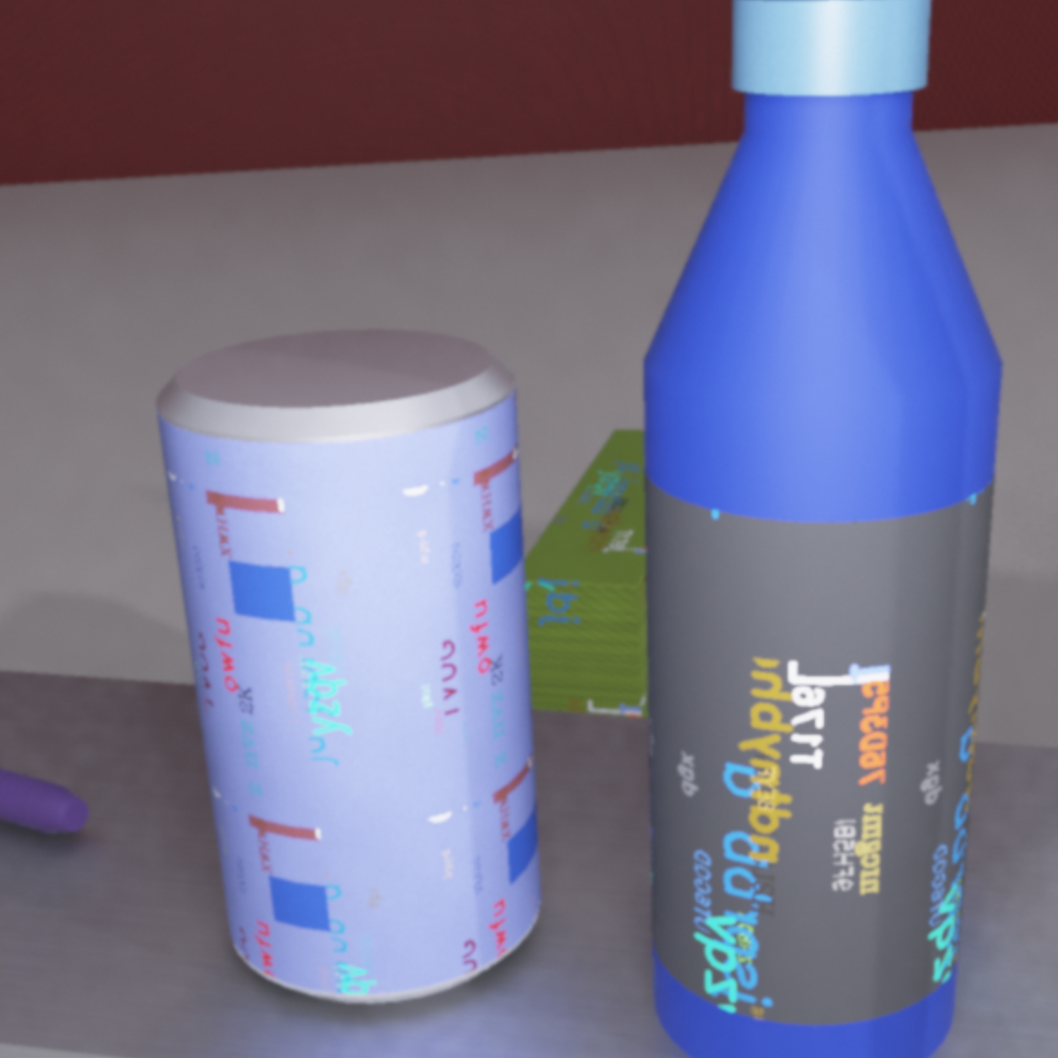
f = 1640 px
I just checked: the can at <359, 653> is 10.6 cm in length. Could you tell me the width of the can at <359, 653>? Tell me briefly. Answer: 5.1 cm
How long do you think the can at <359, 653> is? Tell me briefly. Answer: 10.6 cm.
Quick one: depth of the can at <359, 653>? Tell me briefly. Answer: Depth: 23.7 cm.
